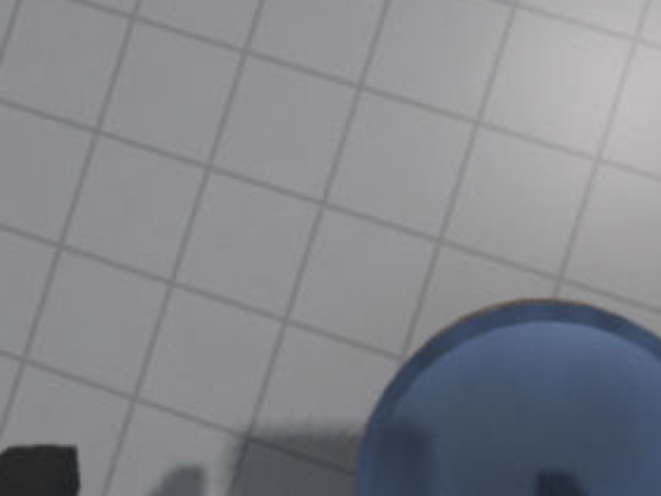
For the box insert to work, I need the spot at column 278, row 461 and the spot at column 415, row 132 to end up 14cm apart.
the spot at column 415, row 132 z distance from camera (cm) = 28
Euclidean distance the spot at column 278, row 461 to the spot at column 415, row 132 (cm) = 9
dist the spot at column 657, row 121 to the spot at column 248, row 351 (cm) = 12
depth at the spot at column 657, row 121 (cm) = 27
